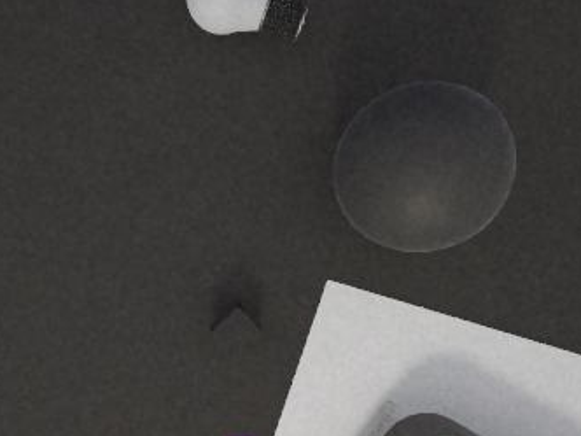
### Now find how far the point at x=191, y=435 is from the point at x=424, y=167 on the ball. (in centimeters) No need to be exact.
Approximately 17cm

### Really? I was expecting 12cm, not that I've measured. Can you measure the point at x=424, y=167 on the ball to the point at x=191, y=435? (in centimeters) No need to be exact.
Approximately 17cm

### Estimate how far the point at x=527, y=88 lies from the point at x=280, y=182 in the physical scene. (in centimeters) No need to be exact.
Approximately 12cm

